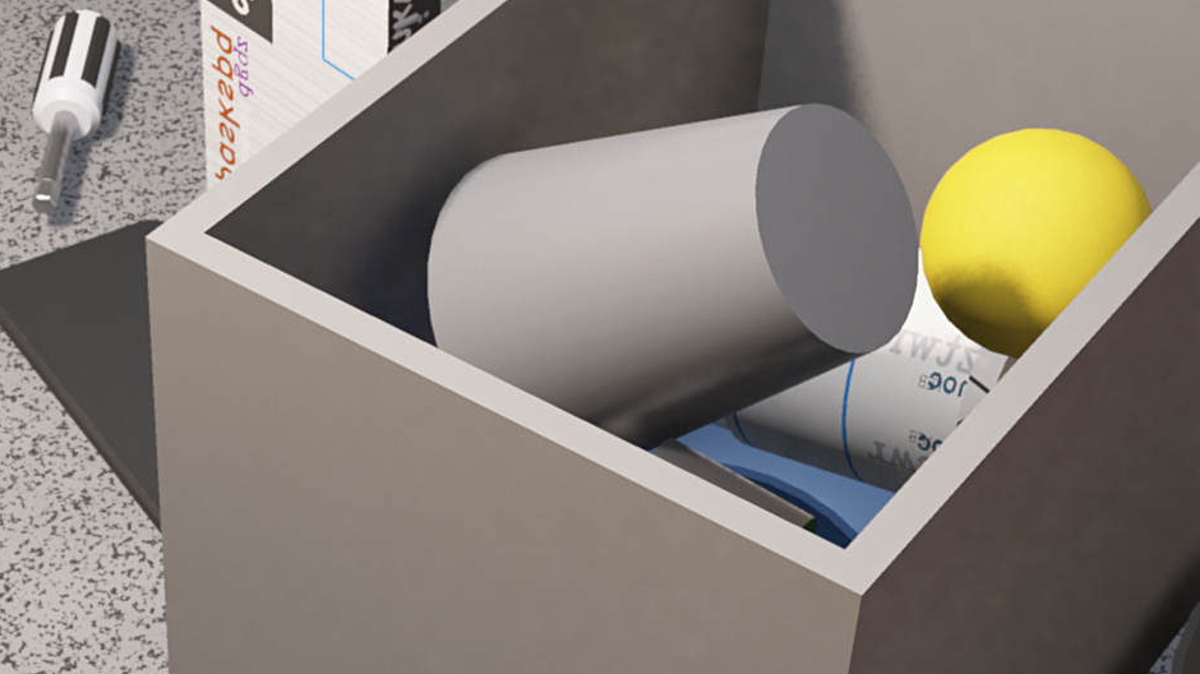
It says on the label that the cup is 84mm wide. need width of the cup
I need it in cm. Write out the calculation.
True size ≈ 8.4 cm (from the question)
No estimate is needed, so the answer is 8.4 cm.
